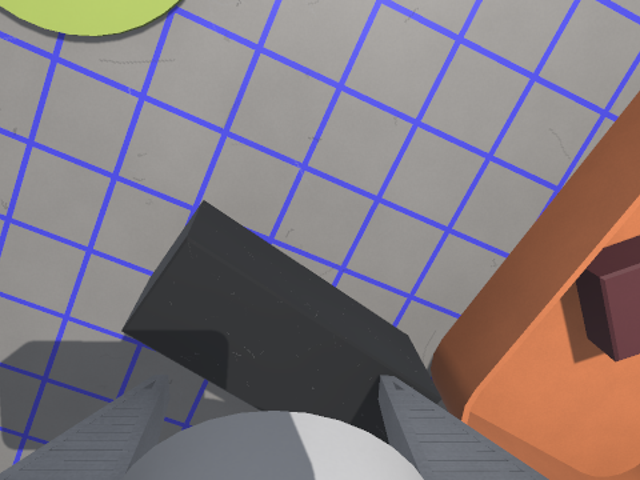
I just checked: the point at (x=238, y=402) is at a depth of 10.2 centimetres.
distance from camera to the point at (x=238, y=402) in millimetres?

102 millimeters

